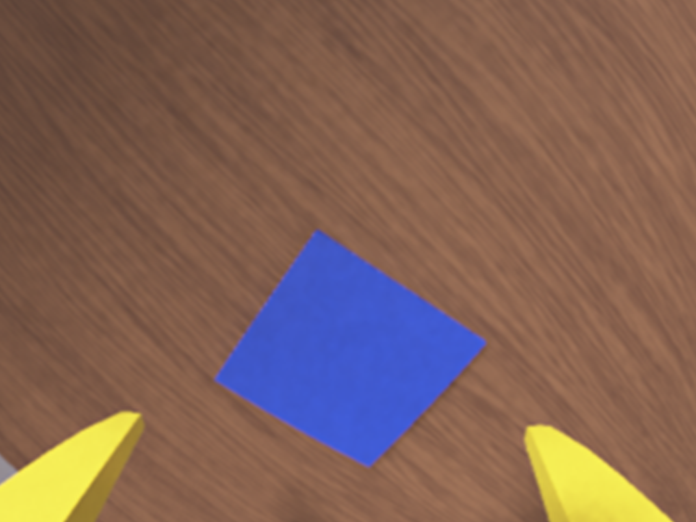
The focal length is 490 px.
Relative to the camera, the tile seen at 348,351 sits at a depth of 7 inches.
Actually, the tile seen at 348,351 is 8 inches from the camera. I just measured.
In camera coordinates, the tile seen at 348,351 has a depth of 8 inches.
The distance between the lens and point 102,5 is 6 inches.
